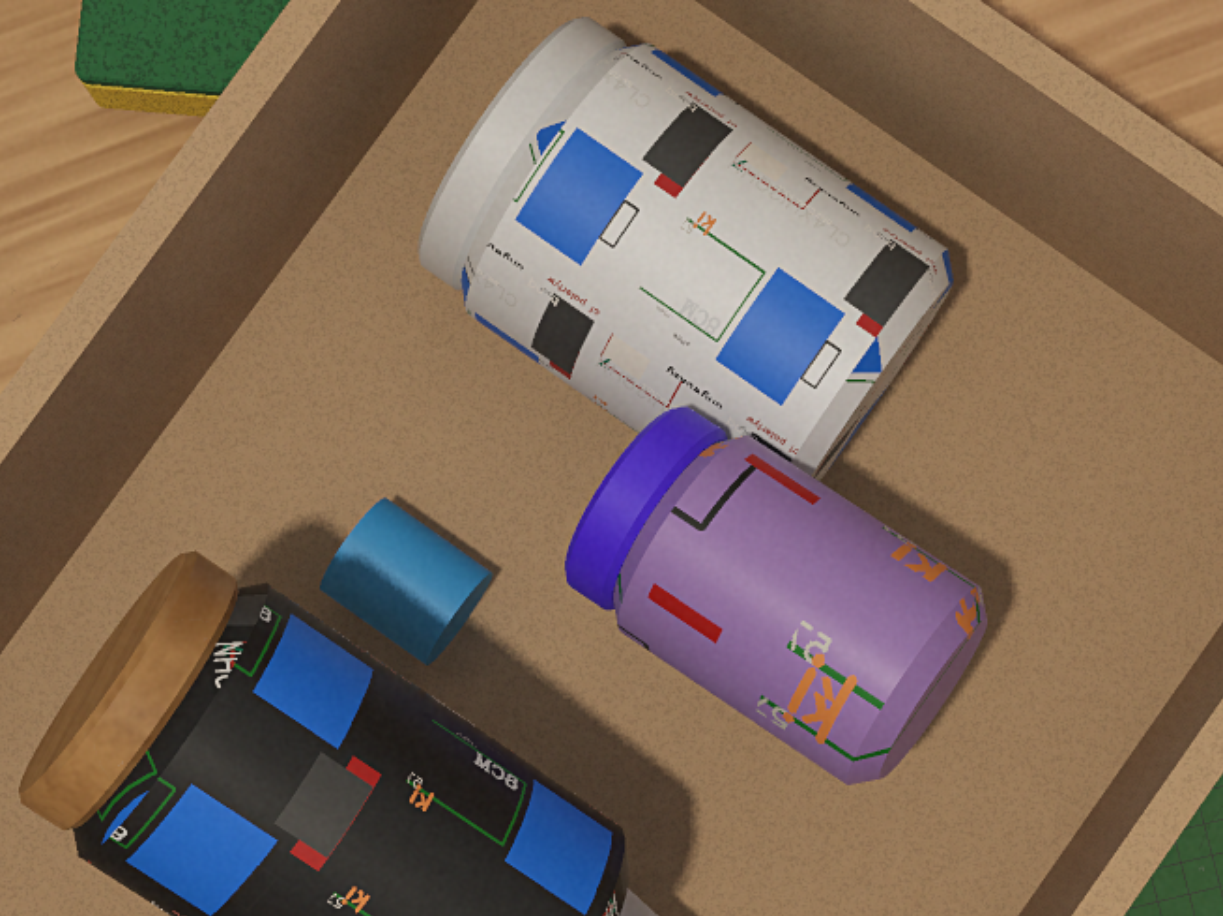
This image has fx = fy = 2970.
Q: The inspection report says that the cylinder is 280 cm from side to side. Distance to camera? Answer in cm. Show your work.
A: 280 cm can't be right, so I'll go by the picture.
Actual size ≈ 4.0 cm
Edge pixels: (346, 538), (463, 622)
Size in the image = √((463 − 346)² + (622 − 538)²) = 144 px
Distance from the camera = focal length × actual size ÷ size in the image = 2970 × 4.0 ÷ 144 = 82.5 cm
